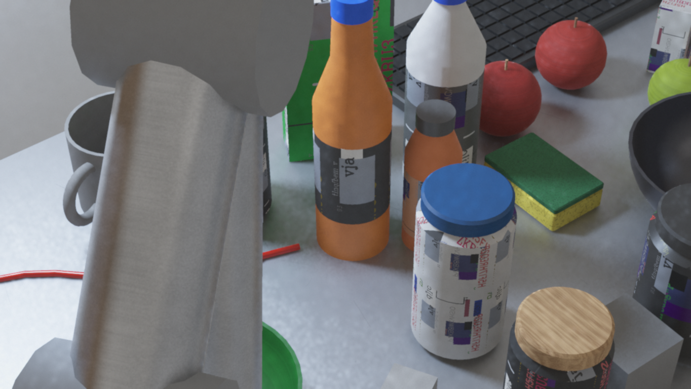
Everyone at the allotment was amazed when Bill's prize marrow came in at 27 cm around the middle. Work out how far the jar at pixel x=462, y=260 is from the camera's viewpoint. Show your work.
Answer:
Actual size ≈ 6.7 cm
Edges: (414, 258), (511, 263)
Size in the image = √((511 − 414)² + (263 − 258)²) = 97 px
Focal length ≈ 1150 px
Distance from the camera = focal length × actual size / size in the image = 1150 × 6.7 / 97 = 79.4 cm
